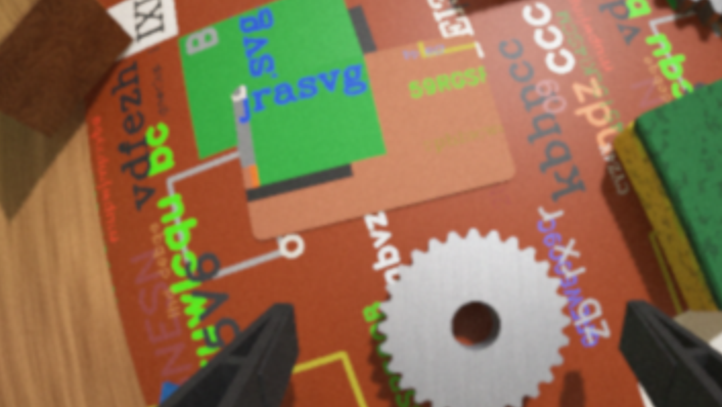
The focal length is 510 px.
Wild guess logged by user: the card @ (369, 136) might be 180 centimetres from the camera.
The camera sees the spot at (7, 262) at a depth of 17.5 centimetres.
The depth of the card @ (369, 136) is 16.4 centimetres.
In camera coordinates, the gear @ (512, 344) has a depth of 13.2 centimetres.
